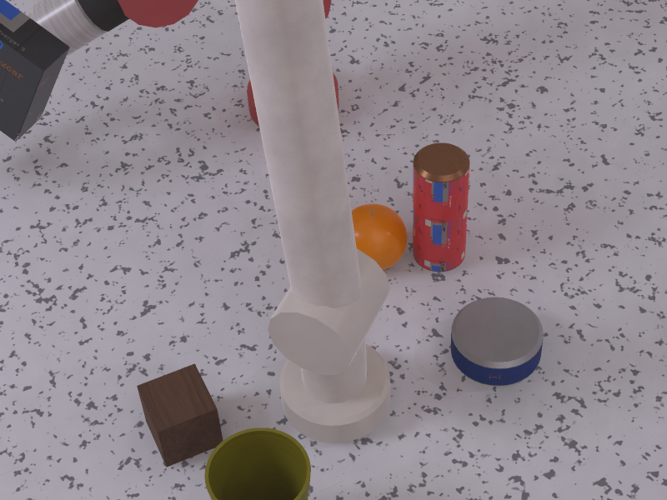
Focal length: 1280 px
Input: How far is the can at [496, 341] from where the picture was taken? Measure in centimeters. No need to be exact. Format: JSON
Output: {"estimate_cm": 118}
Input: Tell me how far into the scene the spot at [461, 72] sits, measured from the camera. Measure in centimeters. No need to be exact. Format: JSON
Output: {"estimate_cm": 149}
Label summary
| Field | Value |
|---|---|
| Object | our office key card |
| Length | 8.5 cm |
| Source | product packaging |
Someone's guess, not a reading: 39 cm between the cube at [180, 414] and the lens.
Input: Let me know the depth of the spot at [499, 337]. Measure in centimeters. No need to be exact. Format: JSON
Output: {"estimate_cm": 118}
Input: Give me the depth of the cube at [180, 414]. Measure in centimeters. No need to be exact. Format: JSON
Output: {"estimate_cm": 111}
